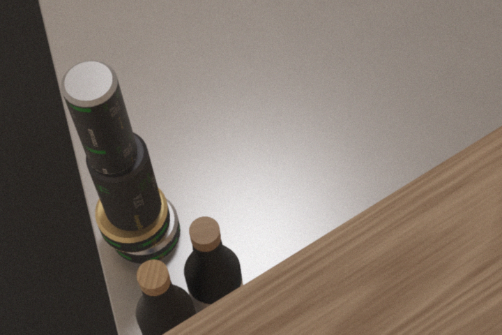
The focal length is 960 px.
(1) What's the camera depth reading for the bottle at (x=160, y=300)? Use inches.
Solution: 36.2in from the camera.
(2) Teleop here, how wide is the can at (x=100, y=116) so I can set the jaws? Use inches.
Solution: Approximately 2in.
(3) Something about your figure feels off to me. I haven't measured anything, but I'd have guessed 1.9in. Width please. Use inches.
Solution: I'd say 2in.
